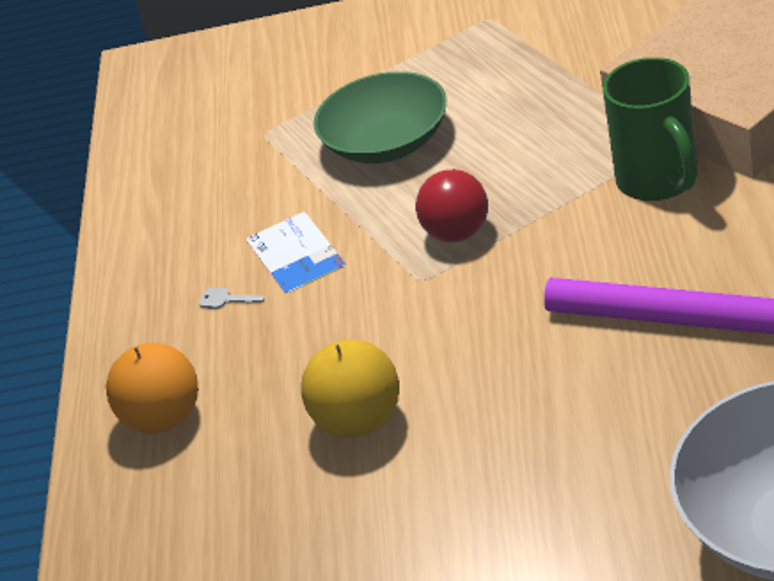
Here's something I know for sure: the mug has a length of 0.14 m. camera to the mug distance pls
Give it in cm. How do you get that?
Physical size = 14.0 cm (your figure)
Endpoints: (643, 59), (657, 199)
Apparent size = sqrt((657 - 643)^2 + (199 - 59)^2) = 141 px
Focal length: about 1700 px
Depth = focal length * physical size / apparent size = 1700 * 14.0 / 141 = 168.8 cm
